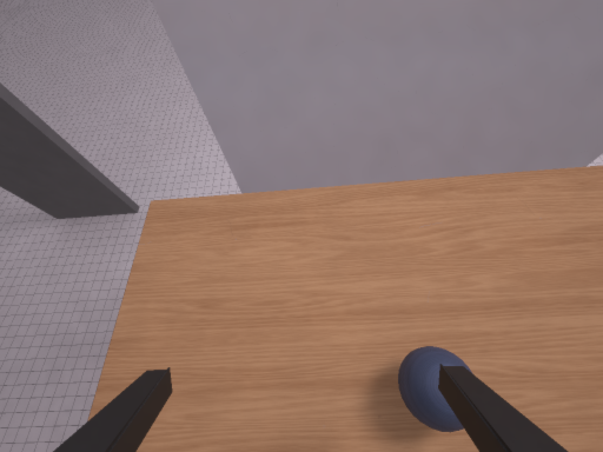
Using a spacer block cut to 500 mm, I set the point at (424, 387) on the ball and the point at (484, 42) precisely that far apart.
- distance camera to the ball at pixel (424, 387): 155 mm
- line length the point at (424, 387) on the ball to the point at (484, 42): 500 mm
